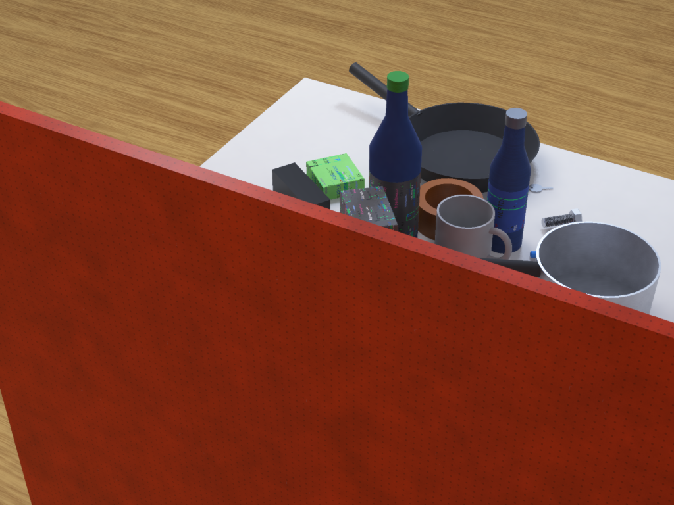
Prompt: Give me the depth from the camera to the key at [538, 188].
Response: 1827mm.

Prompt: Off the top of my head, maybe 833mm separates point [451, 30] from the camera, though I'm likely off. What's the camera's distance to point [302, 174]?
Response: 1793mm.

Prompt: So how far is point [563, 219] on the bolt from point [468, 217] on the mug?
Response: 162mm.

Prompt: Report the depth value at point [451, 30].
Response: 3907mm.

